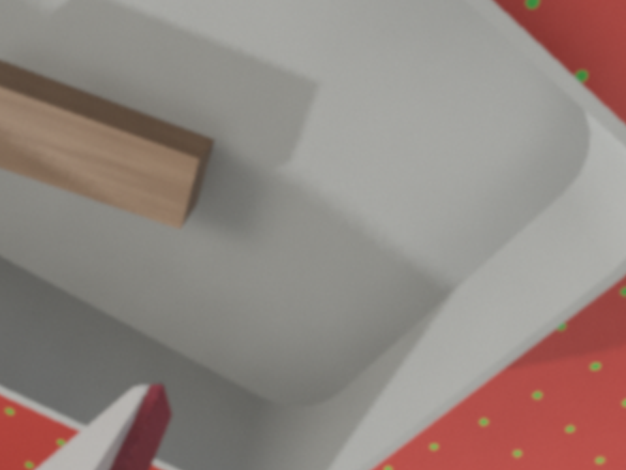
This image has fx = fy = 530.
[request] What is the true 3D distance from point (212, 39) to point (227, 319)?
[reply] roughly 13.2 centimeters
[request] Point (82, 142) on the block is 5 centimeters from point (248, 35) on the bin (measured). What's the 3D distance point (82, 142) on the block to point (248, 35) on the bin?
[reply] 5 centimeters
